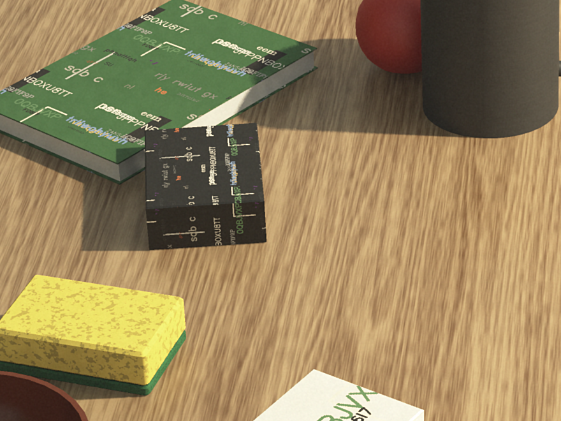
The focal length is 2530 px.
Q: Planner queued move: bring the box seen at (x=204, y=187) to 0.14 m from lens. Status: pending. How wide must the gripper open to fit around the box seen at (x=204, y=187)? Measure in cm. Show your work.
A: Distance from the camera ≈ 147.9 cm
Edges: (145, 190), (262, 182)
Apparent size = √((262 − 145)² + (190 − 182)²) = 117 px
Actual size = distance from the camera × apparent size / focal length = 147.9 × 117 / 2530 = 6.8 cm
